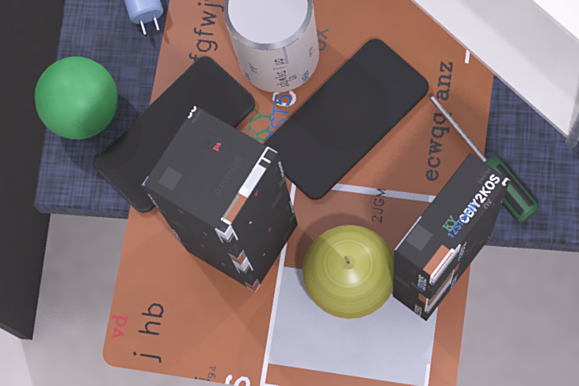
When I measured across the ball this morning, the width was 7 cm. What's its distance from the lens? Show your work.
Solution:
True span ≈ 7.0 cm (as stated)
Endpoints: (34, 98), (117, 98)
Span in pixels = 117 − 34 = 83 px
Focal length ≈ 1240 px
Distance from the camera = focal length × true span ÷ span in pixels = 1240 × 7.0 ÷ 83 = 104.6 cm
